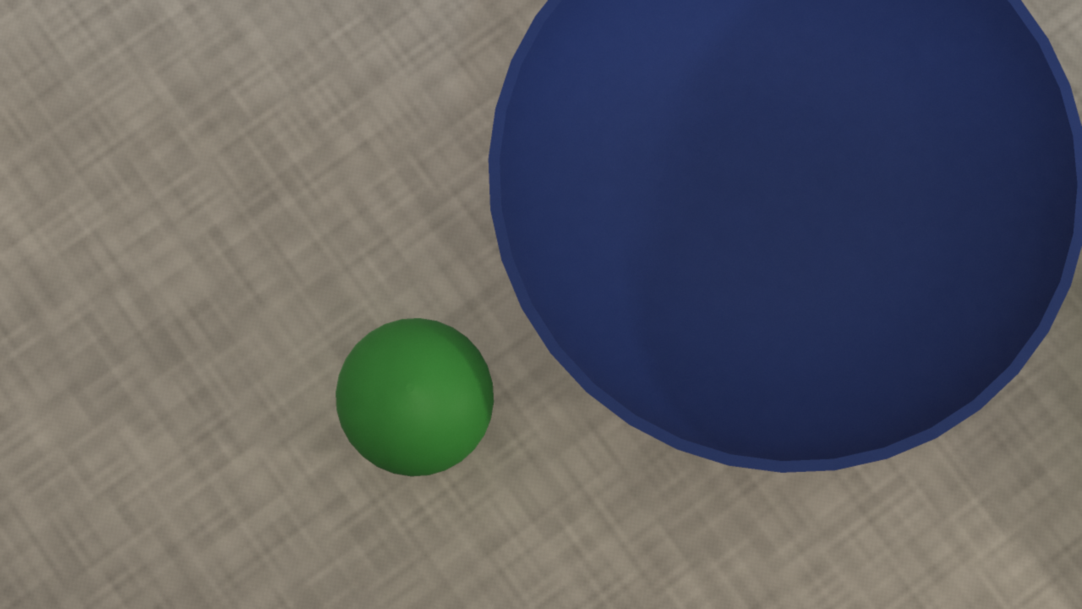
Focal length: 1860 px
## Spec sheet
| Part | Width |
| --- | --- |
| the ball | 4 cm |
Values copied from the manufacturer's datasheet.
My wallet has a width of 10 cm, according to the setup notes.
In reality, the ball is 4 cm wide.
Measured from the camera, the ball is 46 cm away.
